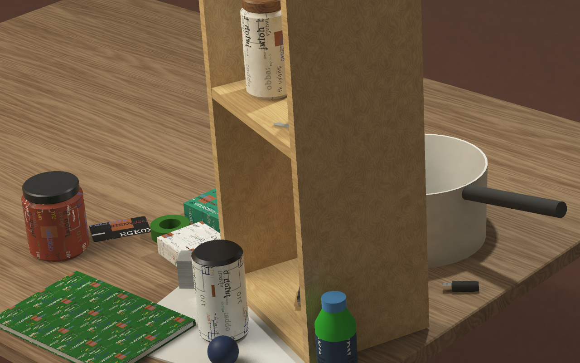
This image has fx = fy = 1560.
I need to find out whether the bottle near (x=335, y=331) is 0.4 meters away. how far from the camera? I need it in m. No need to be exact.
about 1.9 meters
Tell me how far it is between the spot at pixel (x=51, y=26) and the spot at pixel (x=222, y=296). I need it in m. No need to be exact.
about 1.3 meters
